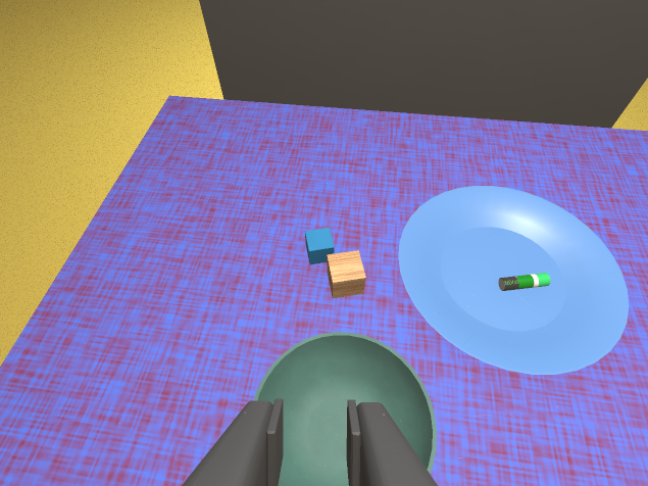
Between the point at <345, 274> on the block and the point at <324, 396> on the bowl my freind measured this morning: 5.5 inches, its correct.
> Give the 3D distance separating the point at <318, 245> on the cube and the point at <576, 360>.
I get 12.4 inches.
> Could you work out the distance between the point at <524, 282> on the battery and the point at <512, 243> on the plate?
2.9 inches
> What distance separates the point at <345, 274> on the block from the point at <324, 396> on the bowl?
Using the given value, 5.5 inches.
